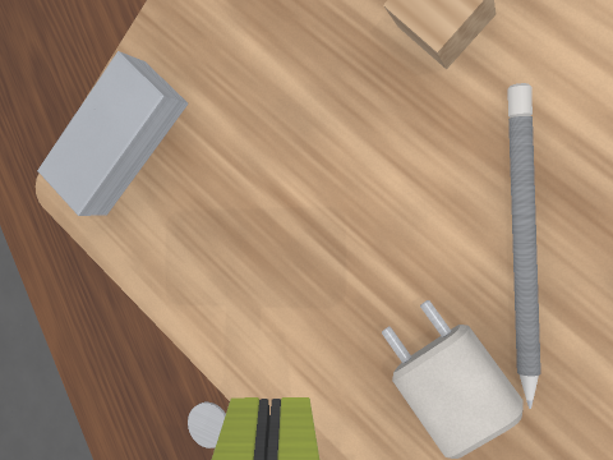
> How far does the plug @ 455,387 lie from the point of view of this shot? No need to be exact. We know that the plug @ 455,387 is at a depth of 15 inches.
15 inches.
